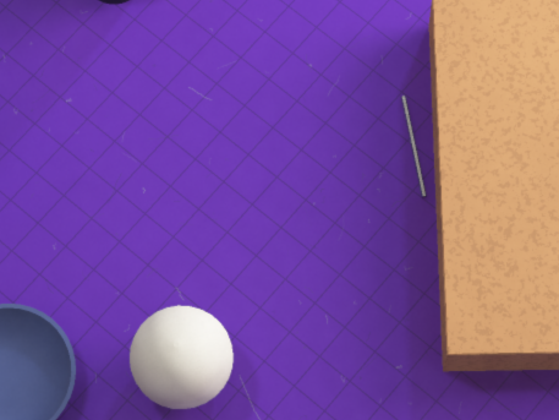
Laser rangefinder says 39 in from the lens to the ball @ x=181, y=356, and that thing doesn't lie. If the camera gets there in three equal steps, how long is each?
13 in
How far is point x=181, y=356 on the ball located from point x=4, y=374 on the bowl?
5.5 in
